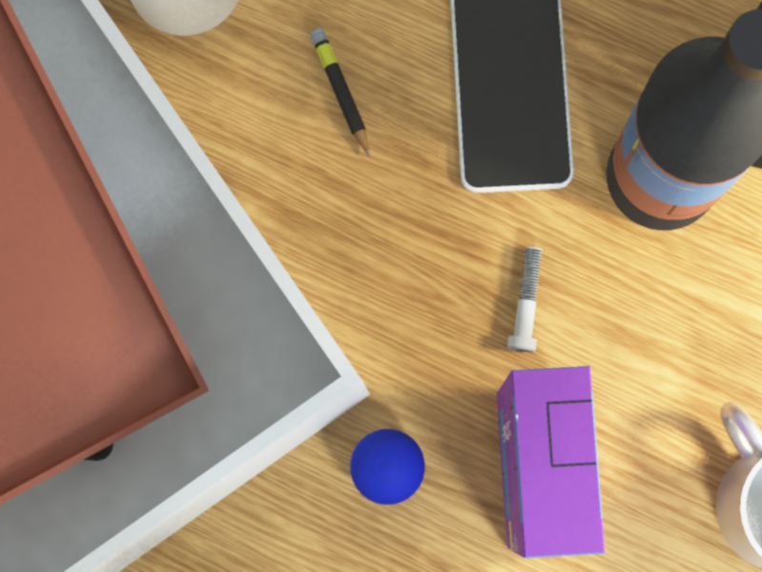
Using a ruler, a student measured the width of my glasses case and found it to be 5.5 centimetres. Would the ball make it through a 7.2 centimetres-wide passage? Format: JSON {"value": true}
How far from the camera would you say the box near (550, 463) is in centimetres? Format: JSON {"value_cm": 78.9}
